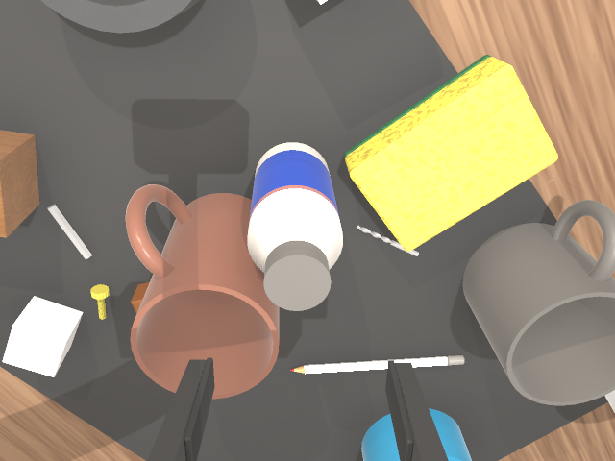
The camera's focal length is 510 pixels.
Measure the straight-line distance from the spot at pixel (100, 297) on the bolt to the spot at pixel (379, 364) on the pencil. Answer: Around 21.8 cm, point to point.
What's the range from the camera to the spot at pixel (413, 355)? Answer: Looks like 41.6 cm.
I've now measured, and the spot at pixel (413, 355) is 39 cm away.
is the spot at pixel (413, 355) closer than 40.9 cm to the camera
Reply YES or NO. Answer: YES.
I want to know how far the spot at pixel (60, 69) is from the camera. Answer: 28.2 cm from the camera.
